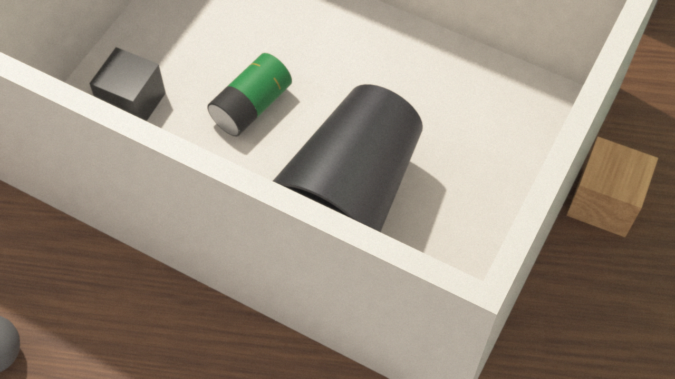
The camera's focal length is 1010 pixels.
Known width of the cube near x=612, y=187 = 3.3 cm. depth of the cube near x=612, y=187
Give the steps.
Actual size = 3.3 cm, as given
Endpoints: (581, 175), (643, 198)
Size in the image = √((643 − 581)² + (198 − 175)²) = 66 px
Distance = focal length × actual size / size in the image = 1010 × 3.3 / 66 = 50.5 cm
